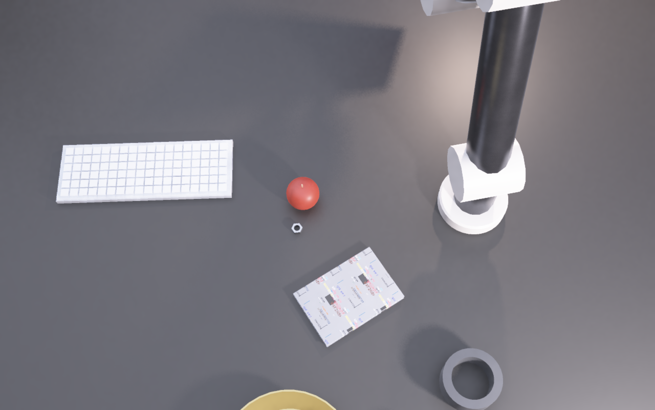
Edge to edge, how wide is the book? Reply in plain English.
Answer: 0.12 m, roughly.
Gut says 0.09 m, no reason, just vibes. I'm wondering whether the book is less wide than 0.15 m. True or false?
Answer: true
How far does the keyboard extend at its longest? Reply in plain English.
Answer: About 0.36 m, I think.
